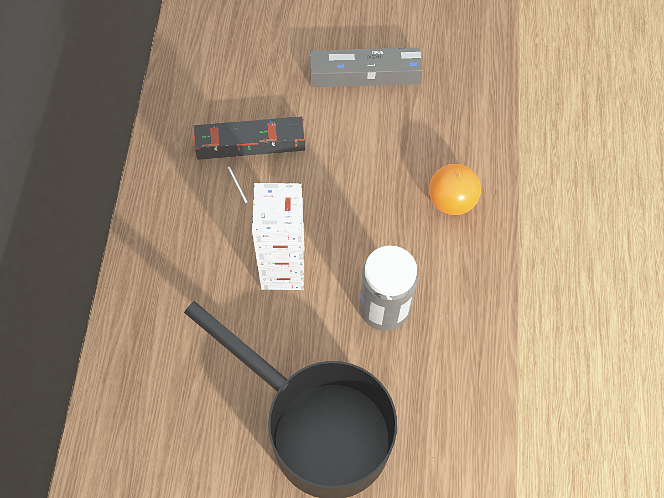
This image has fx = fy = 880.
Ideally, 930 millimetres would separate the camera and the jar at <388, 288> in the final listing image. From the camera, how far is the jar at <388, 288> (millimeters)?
about 1184 millimetres
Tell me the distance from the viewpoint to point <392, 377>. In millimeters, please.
about 1281 millimetres
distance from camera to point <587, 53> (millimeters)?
about 2395 millimetres
